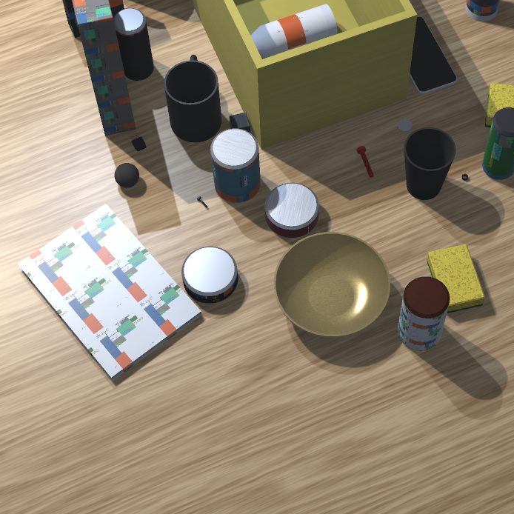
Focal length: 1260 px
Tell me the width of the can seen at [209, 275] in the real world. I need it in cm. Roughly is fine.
8 cm

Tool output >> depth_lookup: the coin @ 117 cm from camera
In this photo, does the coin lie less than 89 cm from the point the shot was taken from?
No

